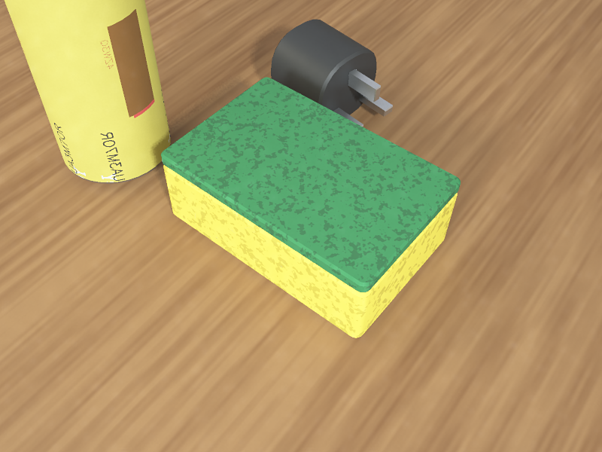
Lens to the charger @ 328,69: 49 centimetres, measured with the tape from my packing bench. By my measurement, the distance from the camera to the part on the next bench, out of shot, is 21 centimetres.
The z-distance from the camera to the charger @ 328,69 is 49 centimetres.
